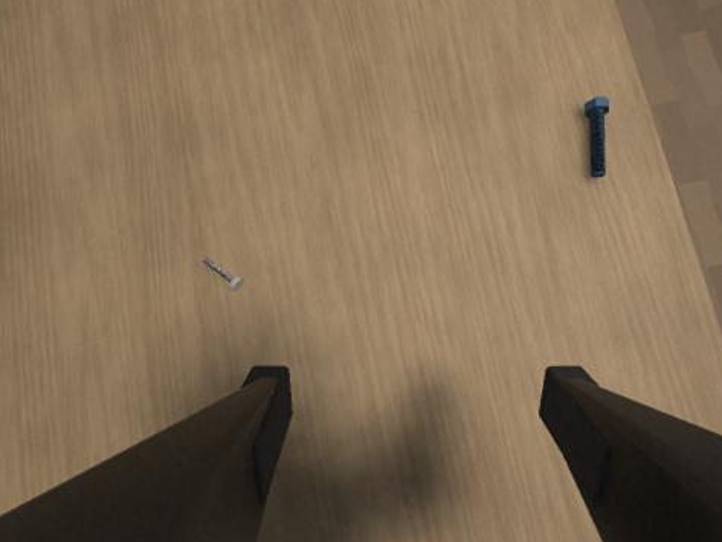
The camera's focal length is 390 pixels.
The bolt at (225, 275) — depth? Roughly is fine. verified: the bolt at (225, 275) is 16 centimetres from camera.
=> 16 centimetres.
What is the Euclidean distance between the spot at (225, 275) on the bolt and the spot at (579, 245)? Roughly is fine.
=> 14 centimetres.
